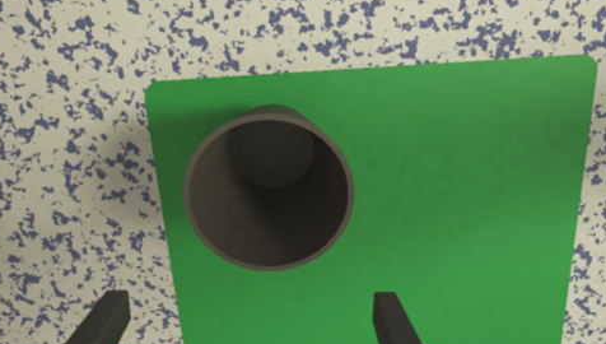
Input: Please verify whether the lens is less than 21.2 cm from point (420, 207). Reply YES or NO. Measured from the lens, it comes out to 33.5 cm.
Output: NO
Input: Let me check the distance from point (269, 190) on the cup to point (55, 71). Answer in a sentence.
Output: It comes to 16.3 cm.
